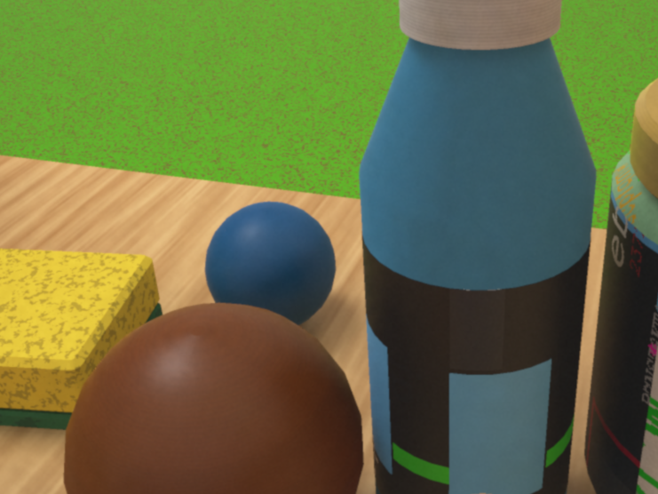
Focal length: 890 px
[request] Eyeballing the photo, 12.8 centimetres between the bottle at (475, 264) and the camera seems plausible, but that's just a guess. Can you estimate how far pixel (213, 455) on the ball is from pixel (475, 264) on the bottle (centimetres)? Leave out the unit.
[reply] 6.3
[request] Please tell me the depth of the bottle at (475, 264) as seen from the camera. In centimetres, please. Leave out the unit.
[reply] 16.4
